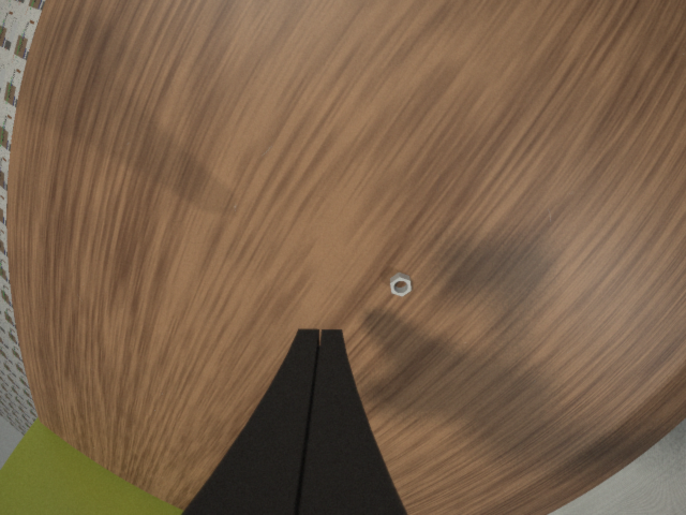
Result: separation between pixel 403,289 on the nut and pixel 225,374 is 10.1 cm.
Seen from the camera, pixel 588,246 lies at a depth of 11.4 cm.
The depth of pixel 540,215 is 11.1 cm.
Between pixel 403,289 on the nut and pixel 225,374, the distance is 10.1 cm.
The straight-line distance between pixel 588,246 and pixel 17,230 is 28.7 cm.
